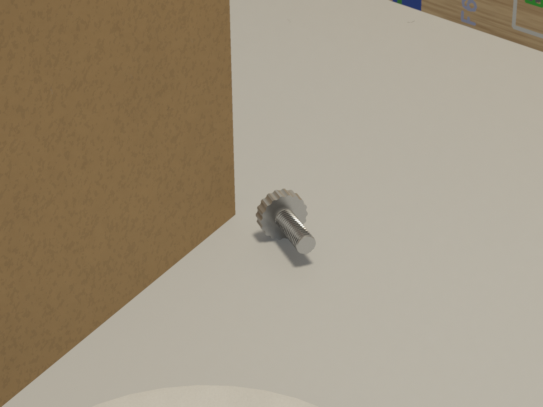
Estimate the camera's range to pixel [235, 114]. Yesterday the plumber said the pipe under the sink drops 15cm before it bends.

~85.7cm.

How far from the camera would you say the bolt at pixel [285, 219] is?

~72.8cm.

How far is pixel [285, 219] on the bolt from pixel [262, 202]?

~1.5cm.

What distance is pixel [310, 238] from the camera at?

~71.5cm.

